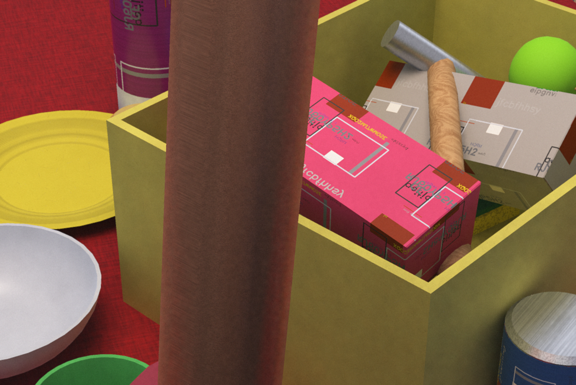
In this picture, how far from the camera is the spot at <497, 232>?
30.7 in.
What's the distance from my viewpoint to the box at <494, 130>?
38.3 in.
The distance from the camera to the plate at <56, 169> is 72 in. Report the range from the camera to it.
72 in.
